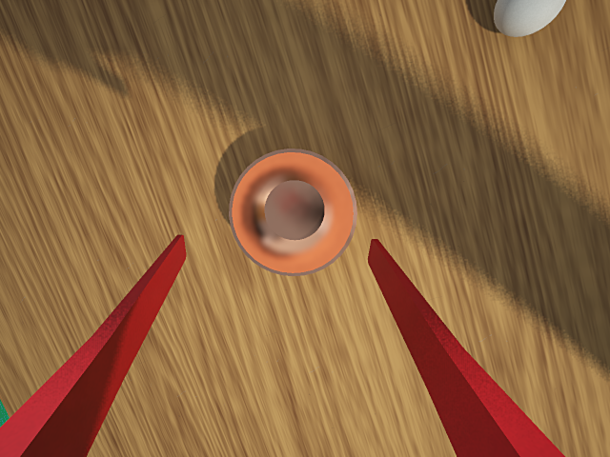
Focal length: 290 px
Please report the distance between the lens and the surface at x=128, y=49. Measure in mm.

The depth is 259 millimetres.

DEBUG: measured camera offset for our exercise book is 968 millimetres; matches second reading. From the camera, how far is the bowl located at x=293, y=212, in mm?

About 274 millimetres.

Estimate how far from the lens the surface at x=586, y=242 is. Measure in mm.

It's roughly 269 millimetres from the lens.

